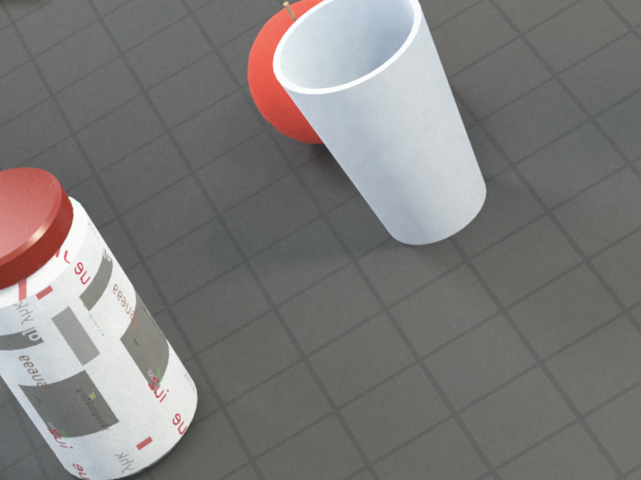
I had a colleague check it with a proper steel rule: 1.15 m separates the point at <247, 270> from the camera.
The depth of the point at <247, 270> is 1.15 m.
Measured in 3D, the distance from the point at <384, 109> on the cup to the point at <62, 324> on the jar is 0.14 m.
